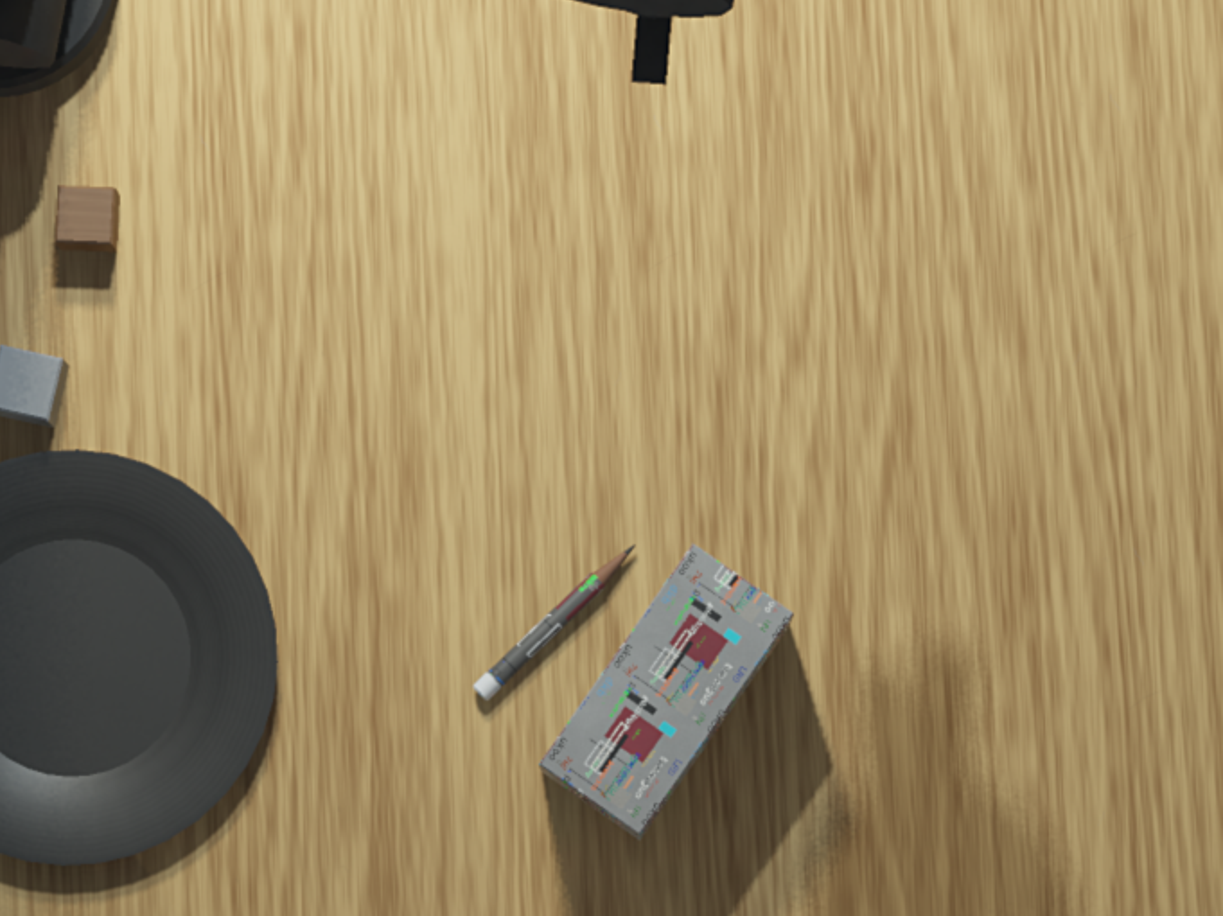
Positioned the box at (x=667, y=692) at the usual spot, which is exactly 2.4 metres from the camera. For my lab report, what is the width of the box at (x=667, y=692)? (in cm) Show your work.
Distance = 240.0 cm (as stated)
Opposite edges: (616, 656), (717, 727)
Apparent span = sqrt((717 - 616)^2 + (727 - 656)^2) = 123 px
Focal length ≈ 5570 px
True span = distance * apparent span / focal length = 240.0 * 123 / 5570 = 5.3 cm
